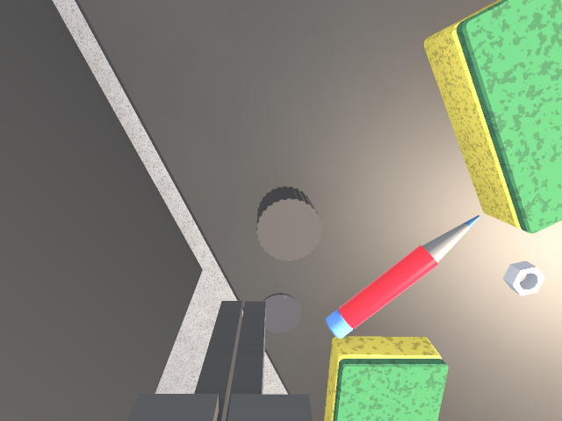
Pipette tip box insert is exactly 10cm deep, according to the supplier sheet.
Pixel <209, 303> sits 120cm from the camera.
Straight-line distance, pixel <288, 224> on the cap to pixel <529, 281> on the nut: 15cm.
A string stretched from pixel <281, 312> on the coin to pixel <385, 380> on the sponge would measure 6cm.
